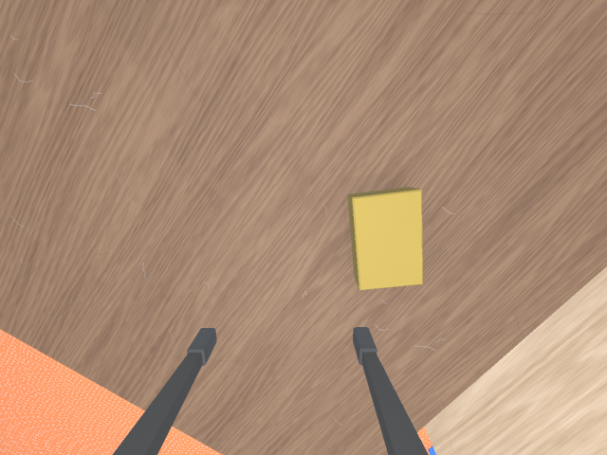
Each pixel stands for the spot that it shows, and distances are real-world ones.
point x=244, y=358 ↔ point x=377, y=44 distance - 11.9in.
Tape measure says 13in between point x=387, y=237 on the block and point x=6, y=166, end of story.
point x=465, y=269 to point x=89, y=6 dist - 14.5in.
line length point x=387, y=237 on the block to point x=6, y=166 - 13in.
